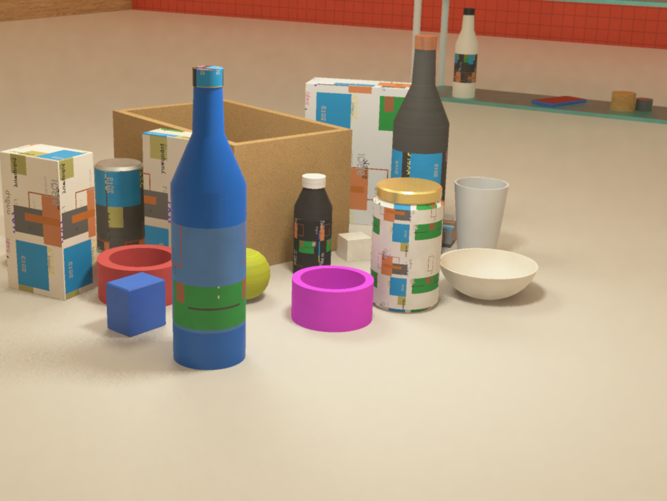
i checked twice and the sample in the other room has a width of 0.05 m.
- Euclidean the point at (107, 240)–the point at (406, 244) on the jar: 0.44 m
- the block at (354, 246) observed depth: 1.41 m
